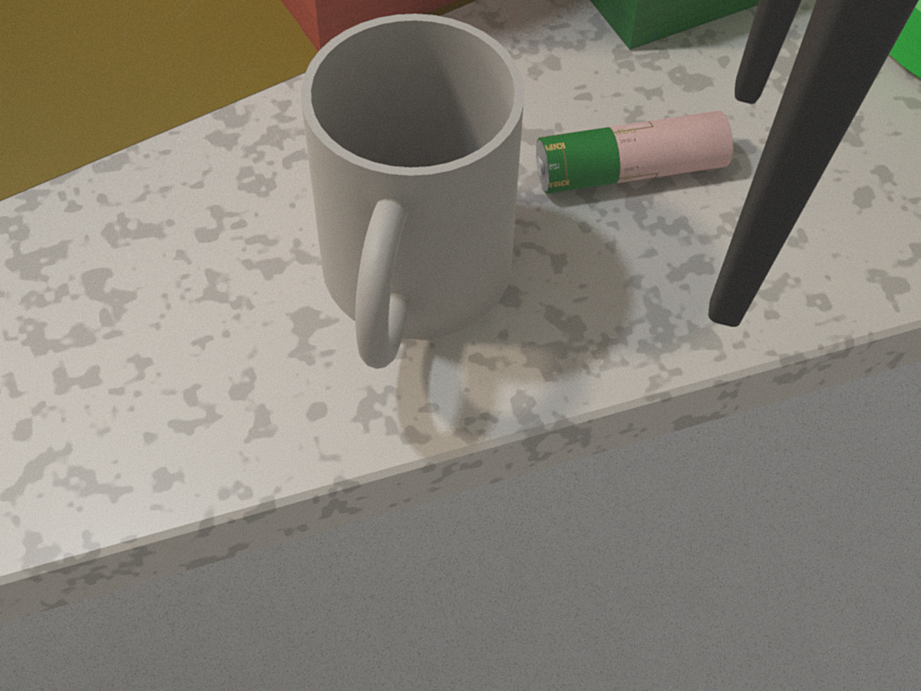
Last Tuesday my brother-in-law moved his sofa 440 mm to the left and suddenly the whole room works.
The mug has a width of 65 mm.
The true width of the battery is 20 mm.
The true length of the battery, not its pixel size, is 72 mm.
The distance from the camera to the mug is 391 mm.
